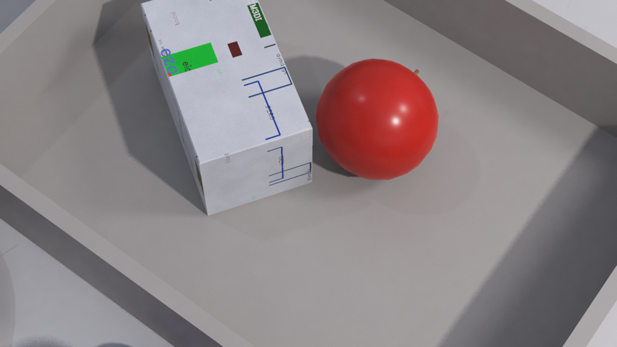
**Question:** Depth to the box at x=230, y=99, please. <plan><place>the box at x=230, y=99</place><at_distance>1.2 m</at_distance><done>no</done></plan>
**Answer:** Close to 0.699 m.

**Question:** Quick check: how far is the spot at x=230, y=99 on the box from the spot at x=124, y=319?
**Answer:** 0.152 m

